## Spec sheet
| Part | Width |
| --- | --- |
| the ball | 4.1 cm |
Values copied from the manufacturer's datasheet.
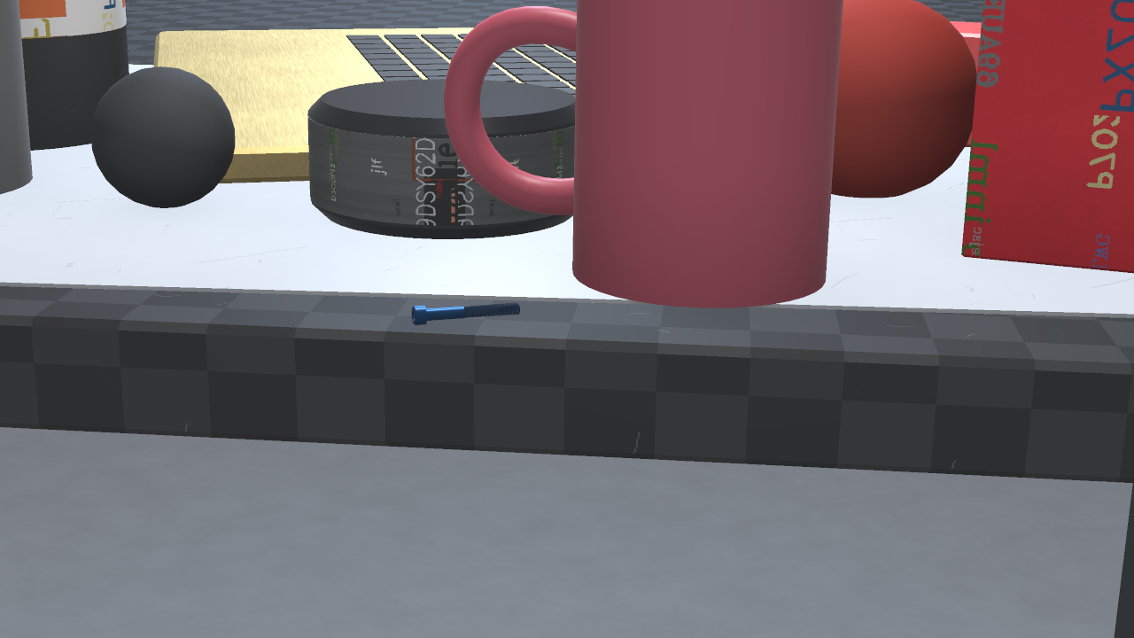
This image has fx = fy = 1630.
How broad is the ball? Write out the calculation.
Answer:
Physical size ~ 4.1 cm (your figure)
No estimate is needed, so the answer is 4.1 cm.
